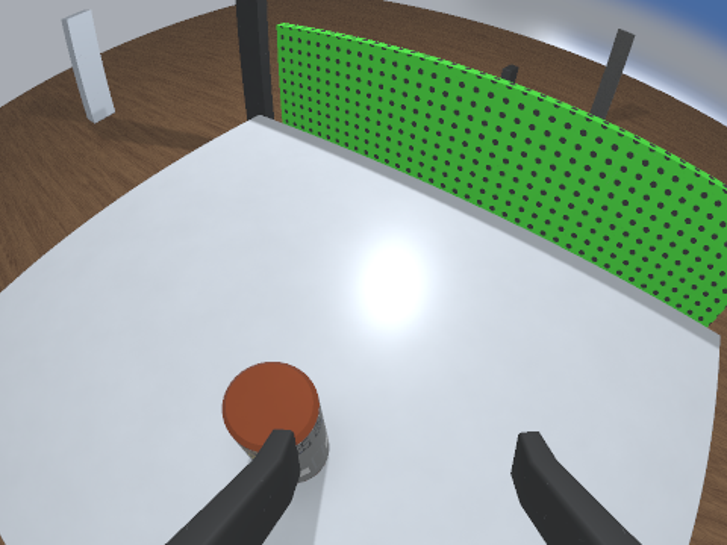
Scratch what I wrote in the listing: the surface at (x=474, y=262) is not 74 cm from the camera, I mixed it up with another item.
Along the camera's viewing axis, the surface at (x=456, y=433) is 38 cm out.
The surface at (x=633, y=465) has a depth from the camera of 34 cm.
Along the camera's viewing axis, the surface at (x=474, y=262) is 53 cm out.
